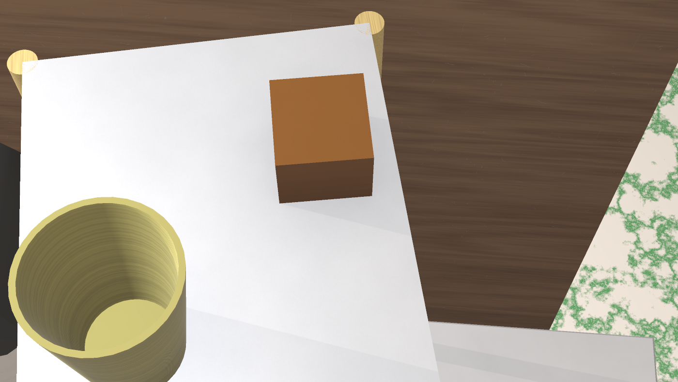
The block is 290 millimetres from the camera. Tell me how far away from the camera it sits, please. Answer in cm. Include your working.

Depth ≈ 29.0 cm, as given
Answer: 29.0 cm
